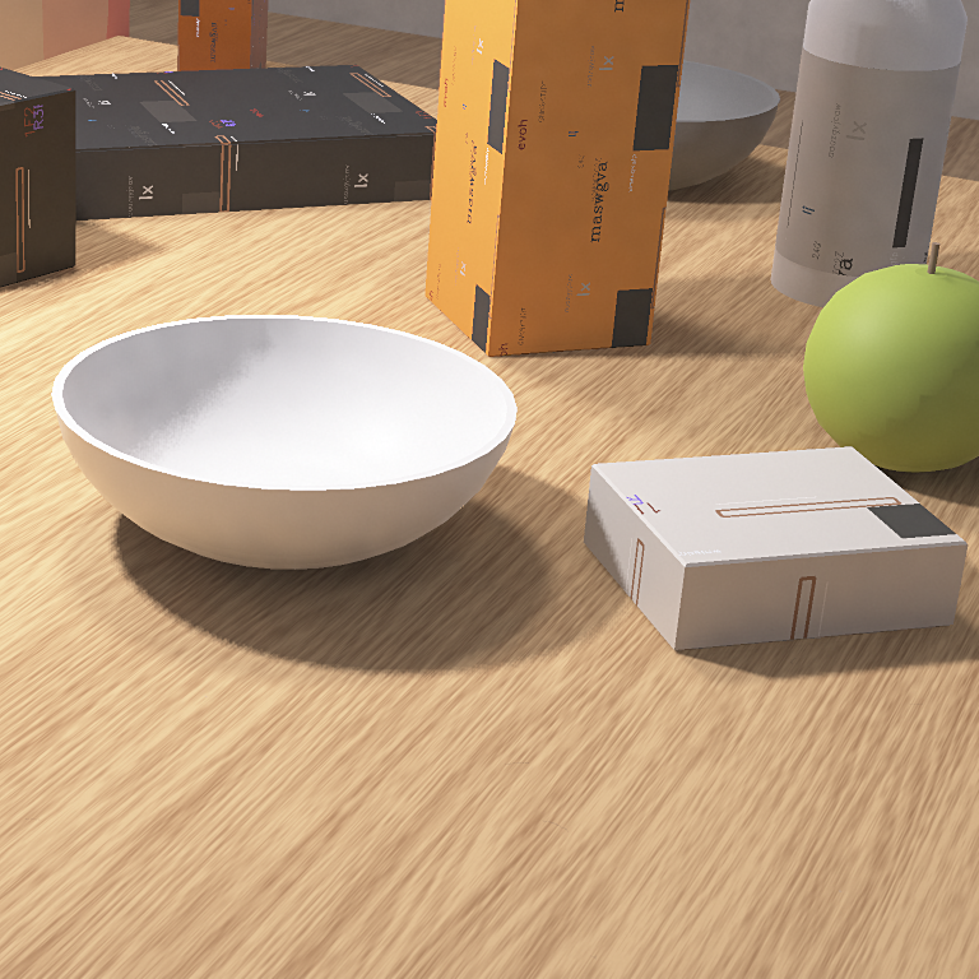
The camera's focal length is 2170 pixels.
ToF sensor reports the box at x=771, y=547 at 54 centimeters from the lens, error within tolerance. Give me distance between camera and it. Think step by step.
Distance from the camera = 54.0 cm (from the question)
There's nothing to calculate: the depth is 54.0 cm.
